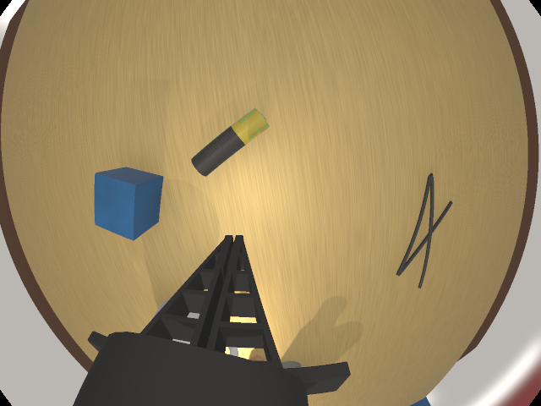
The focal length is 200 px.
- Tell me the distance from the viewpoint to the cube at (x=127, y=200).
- approximately 5.4 in
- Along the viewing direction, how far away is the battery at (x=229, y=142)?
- approximately 6.2 in
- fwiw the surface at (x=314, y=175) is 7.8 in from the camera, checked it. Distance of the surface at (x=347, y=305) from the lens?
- approximately 9.6 in
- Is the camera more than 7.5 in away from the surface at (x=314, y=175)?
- yep
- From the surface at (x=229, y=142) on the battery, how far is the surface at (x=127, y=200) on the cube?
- approximately 4.1 in
